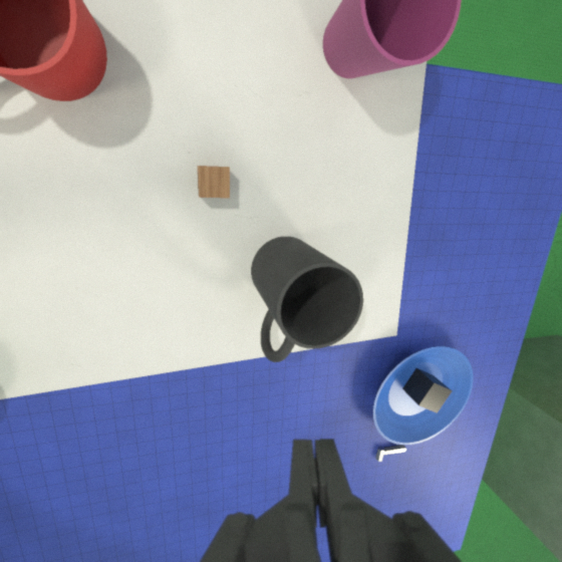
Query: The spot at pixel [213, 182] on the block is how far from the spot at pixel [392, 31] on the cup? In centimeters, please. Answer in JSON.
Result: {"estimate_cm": 19.8}
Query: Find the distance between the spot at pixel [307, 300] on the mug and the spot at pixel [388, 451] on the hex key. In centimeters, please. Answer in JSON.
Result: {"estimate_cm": 28.7}
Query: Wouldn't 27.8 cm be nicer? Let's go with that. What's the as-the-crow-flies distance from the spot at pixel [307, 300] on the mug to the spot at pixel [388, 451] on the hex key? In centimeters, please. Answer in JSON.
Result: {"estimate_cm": 28.7}
